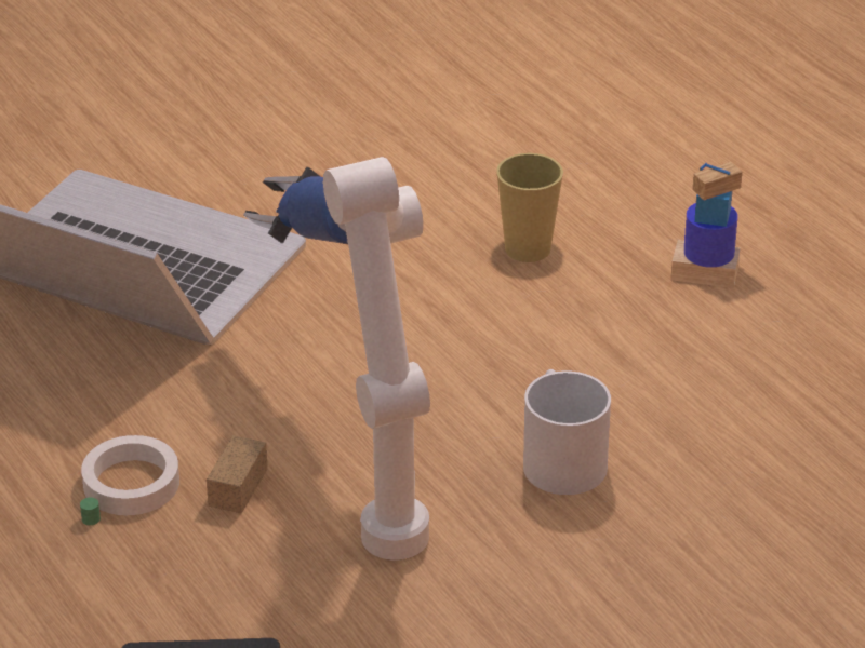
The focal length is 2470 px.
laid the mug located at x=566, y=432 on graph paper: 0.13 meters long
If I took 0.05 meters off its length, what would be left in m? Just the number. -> 0.08
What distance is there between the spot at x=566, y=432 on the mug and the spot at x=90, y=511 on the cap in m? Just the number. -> 0.5
